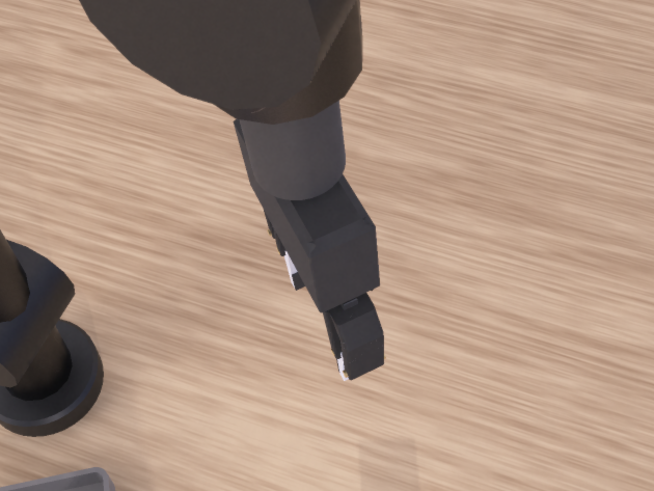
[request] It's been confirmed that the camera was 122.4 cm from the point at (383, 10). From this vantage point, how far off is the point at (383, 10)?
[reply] 122.4 cm.
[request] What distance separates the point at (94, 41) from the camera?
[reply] 119.6 cm.
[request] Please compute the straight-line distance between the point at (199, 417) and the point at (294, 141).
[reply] 58.2 cm.
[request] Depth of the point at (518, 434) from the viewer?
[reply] 89.3 cm.
